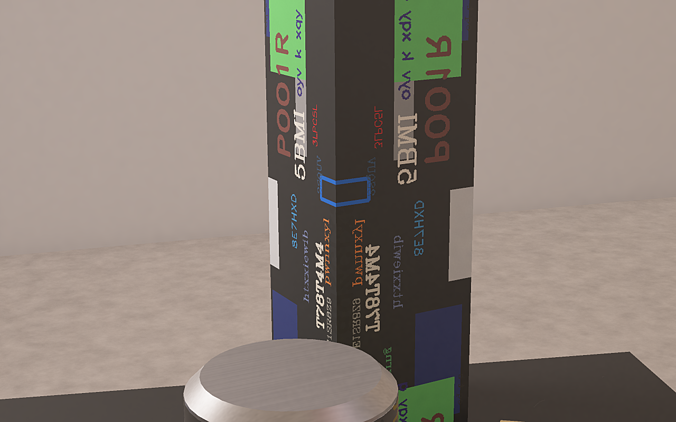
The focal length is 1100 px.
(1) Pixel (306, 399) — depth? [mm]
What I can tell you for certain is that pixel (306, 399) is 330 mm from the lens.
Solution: 330
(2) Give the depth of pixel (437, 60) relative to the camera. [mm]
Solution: 620
